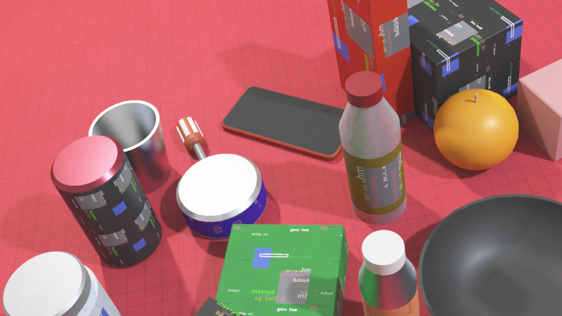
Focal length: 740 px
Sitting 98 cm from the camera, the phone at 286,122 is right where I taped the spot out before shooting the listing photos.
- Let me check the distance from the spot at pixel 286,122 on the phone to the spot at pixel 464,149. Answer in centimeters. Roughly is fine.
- 25 cm
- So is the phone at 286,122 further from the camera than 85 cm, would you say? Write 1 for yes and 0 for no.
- 1
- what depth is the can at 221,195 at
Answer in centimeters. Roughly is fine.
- The depth is 87 cm.
